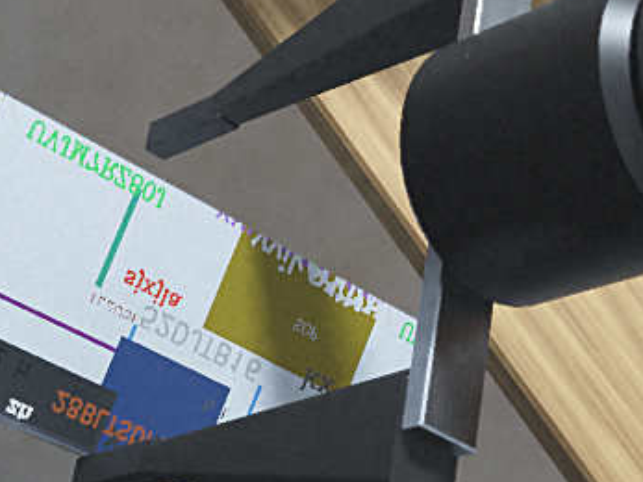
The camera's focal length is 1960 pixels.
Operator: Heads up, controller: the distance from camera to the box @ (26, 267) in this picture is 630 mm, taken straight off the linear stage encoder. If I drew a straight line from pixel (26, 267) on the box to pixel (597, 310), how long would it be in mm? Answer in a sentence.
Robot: It comes to 320 mm.
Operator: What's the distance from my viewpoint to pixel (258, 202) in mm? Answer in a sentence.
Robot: It's 1956 mm away.
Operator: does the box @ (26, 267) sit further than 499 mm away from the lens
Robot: yes
